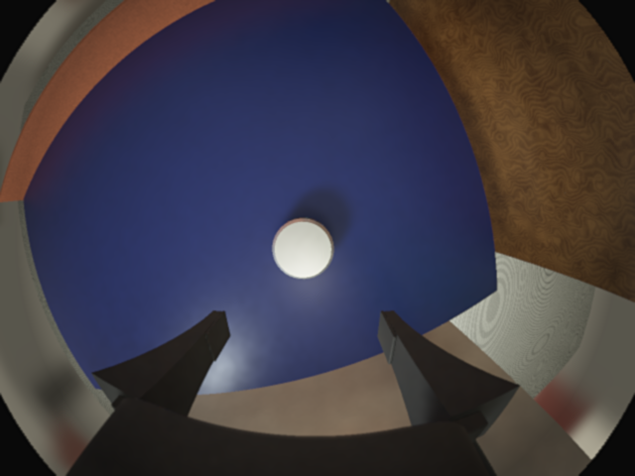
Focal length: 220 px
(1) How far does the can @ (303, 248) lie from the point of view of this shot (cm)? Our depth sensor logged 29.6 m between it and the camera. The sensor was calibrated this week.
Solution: It looks closer to 29.6 centimeters, so I'd double-check that 29.6 m.
